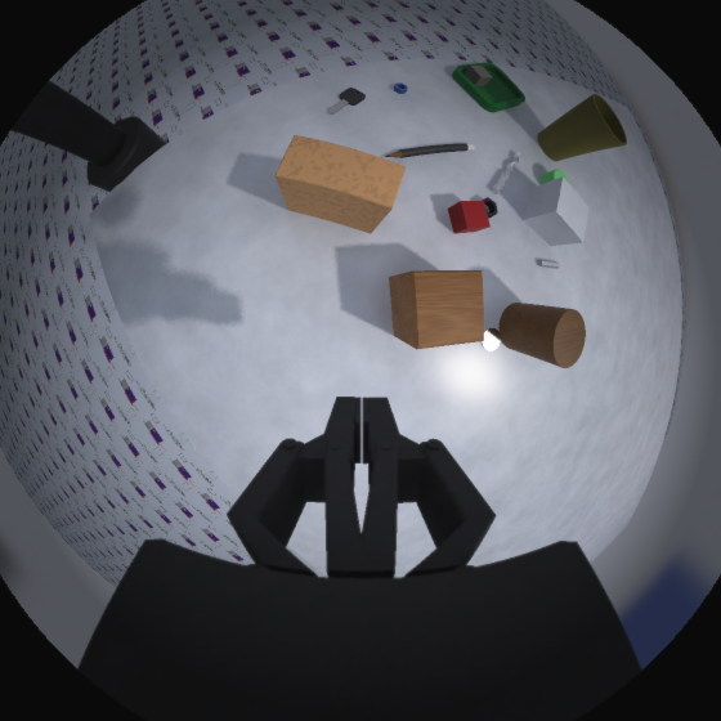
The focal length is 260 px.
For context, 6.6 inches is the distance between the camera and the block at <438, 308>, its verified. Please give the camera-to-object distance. 6.6 inches.
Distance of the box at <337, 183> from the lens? 5.1 inches.
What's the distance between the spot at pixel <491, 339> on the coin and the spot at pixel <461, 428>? 4 inches.
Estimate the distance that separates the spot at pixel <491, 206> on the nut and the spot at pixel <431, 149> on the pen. 3.2 inches.
